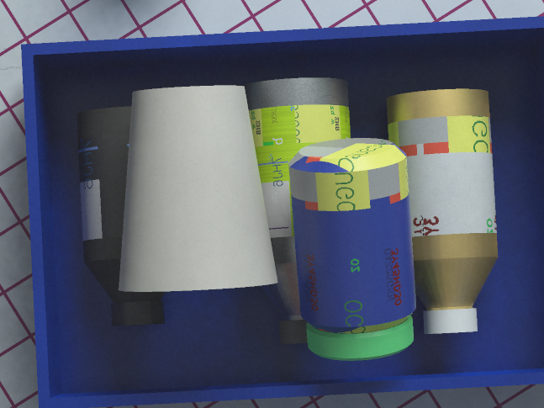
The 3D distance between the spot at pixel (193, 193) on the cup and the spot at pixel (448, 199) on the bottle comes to 15.6 cm.
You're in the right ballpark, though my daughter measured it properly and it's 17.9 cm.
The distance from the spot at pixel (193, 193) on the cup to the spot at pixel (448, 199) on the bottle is 17.9 cm.
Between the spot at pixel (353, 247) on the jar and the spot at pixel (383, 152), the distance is 6 cm.
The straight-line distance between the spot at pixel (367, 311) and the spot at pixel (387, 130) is 17.9 cm.
